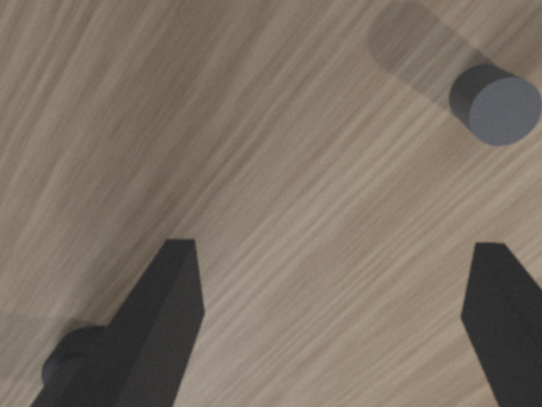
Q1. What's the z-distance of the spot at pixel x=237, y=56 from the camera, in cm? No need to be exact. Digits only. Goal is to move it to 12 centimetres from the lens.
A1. 22

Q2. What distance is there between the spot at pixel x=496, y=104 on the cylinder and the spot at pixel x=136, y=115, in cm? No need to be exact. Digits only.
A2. 20

